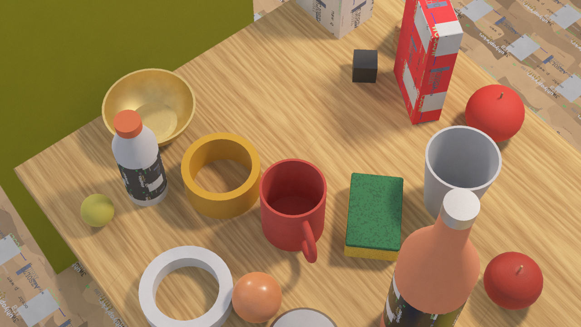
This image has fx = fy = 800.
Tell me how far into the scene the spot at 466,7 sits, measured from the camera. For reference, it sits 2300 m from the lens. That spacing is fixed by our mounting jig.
About 2285 millimetres, going by the photo. Is 2300 m a typo?
